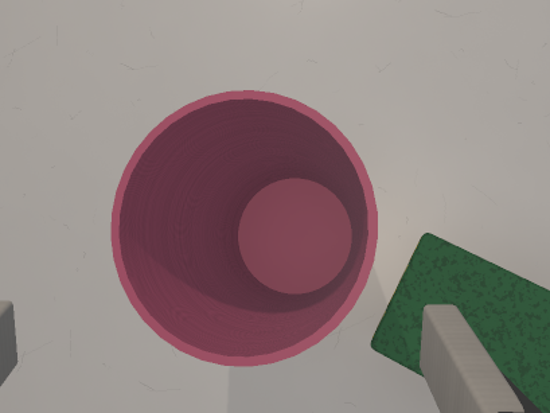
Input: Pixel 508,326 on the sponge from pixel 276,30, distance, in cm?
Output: About 18.1 cm
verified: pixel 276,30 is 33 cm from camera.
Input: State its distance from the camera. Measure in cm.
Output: 33 cm
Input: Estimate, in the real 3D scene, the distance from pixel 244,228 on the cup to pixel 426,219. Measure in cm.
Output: About 9 cm
